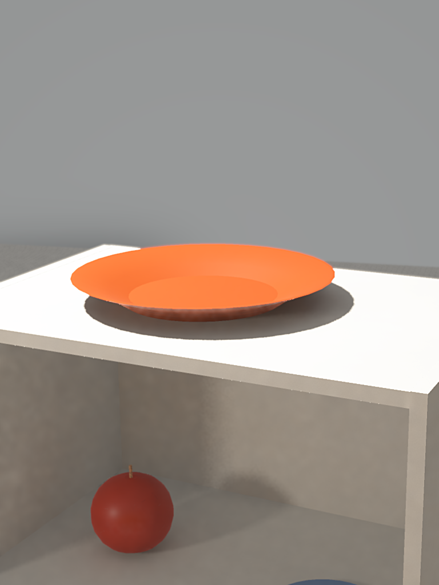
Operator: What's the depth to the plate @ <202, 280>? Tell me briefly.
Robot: That's 78.8 centimetres.
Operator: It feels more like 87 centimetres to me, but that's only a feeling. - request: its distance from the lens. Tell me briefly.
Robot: I'd say 78.8 centimetres.
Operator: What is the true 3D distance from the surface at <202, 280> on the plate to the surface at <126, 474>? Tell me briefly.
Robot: That's roughly 17.1 centimetres.
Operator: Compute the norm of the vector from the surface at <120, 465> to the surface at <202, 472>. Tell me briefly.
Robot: About 8.6 centimetres, straight-line.
